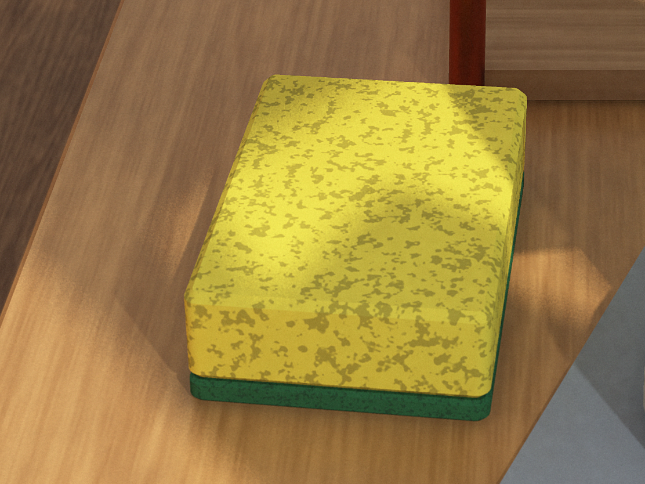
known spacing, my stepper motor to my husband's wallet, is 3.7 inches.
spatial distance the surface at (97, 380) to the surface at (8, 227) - 56 inches
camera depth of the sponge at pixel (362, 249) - 19.6 inches
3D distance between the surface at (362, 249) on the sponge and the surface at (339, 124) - 2.3 inches
